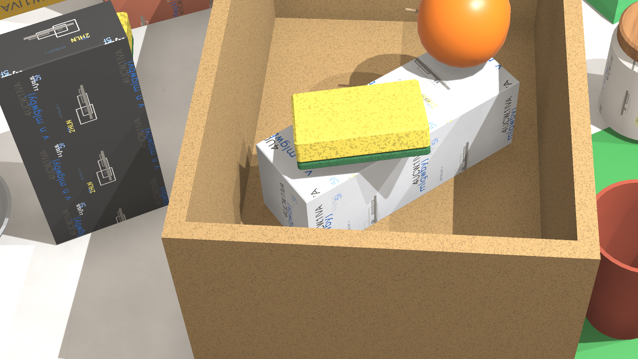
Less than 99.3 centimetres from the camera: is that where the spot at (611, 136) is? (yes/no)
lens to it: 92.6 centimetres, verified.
yes
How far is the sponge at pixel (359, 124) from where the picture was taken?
79.6 centimetres
